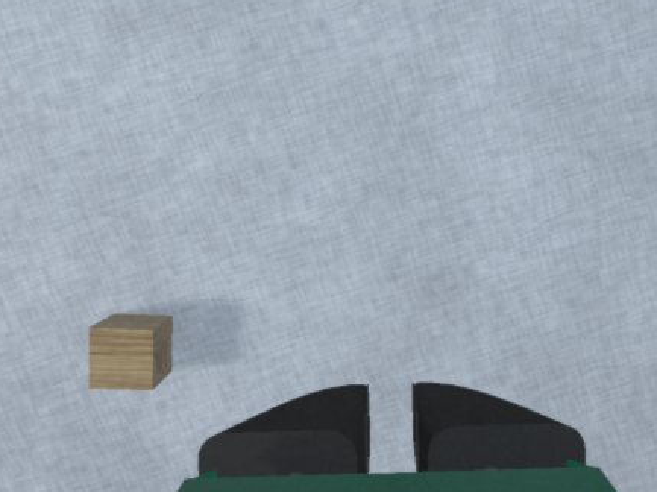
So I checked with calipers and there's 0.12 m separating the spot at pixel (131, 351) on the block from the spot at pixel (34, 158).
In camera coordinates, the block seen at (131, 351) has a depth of 0.32 m.
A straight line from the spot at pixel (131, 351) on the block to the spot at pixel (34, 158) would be 0.12 m long.
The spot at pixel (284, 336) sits 0.35 m from the camera.
